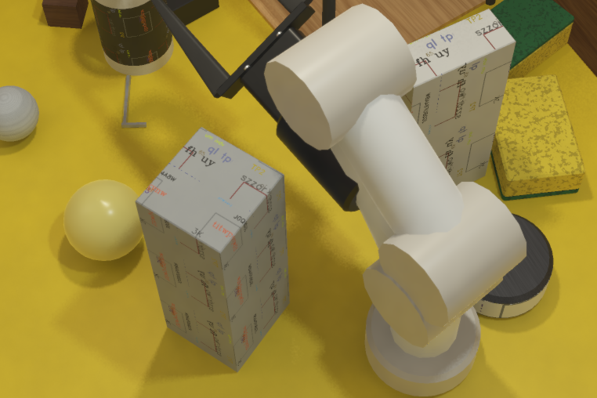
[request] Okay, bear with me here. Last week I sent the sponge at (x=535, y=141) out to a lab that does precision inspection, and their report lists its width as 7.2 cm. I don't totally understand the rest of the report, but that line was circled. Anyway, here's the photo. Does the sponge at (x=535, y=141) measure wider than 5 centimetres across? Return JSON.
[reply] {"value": true}
